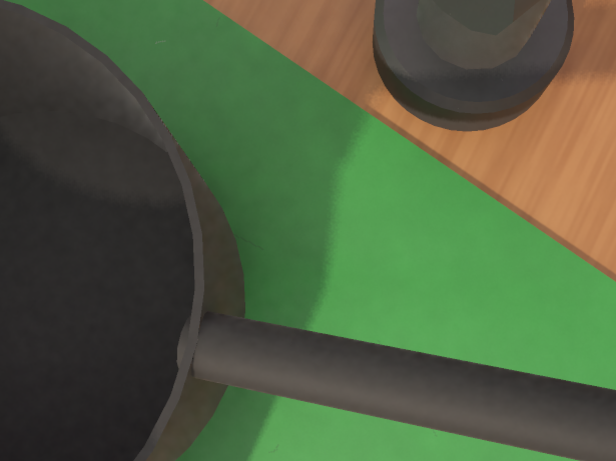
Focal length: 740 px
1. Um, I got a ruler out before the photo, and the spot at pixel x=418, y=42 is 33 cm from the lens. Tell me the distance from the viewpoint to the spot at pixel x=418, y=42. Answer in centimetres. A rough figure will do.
33 cm
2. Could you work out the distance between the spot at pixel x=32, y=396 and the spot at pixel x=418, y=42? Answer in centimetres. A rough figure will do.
~23 cm
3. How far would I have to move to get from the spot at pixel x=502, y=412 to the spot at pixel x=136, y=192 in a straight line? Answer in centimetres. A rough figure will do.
~21 cm
